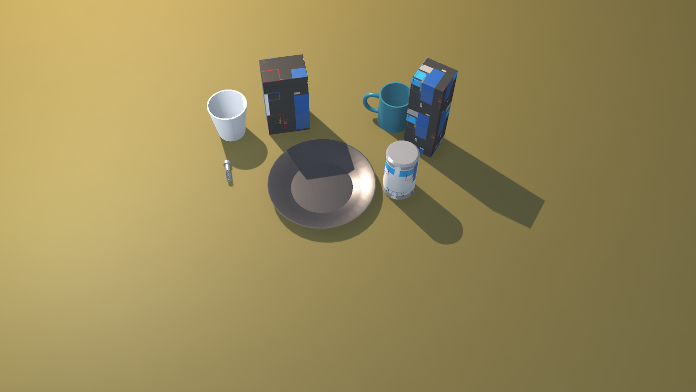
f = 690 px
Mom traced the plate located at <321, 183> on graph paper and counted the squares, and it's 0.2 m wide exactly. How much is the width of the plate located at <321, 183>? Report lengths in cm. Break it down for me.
Real size ≈ 20.0 cm (given)
So the width is 20.0 cm.
